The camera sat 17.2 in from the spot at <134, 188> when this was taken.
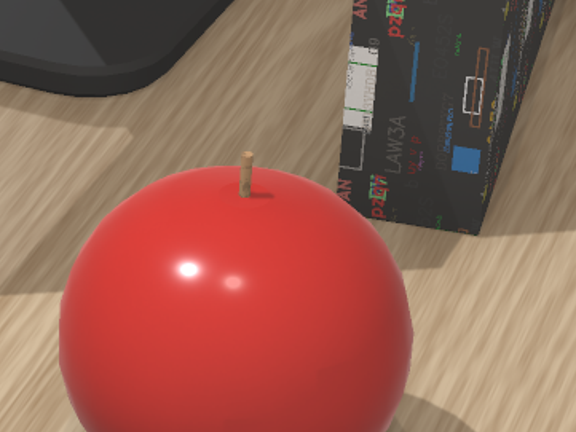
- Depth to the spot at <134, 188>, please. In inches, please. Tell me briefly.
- The stated value is 17.2 in.
